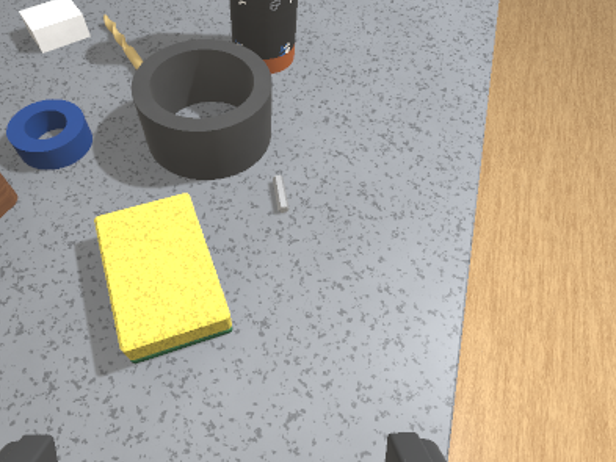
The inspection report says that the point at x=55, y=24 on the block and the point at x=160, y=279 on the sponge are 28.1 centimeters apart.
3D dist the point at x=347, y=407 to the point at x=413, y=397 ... 3.8 centimeters.
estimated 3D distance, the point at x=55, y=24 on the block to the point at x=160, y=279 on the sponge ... 28.1 centimeters.
